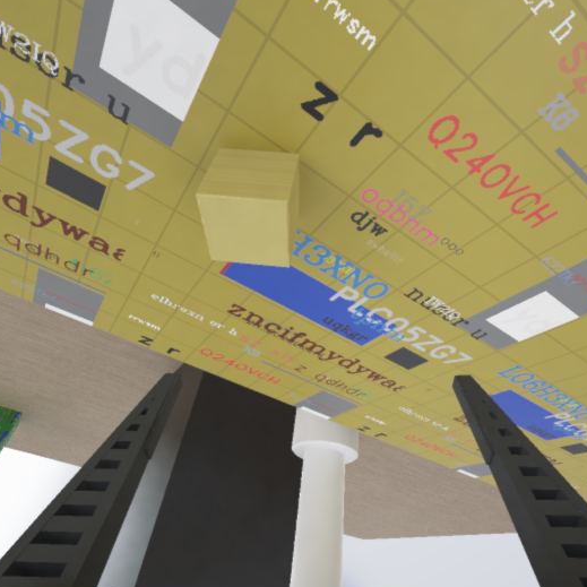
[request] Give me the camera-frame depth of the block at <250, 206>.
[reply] Relative to the camera, the block at <250, 206> sits at a depth of 16.6 centimeters.
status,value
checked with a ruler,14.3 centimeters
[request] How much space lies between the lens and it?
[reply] Seen from the camera, the block at <250, 206> lies at a depth of 14.3 centimeters.
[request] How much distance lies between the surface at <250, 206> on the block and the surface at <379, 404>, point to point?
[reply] The 3D distance between the surface at <250, 206> on the block and the surface at <379, 404> comes to 26.6 centimeters.
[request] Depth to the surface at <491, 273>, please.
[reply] The depth of the surface at <491, 273> is 20.2 centimeters.
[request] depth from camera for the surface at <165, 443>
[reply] In camera coordinates, the surface at <165, 443> has a depth of 116.3 centimeters.
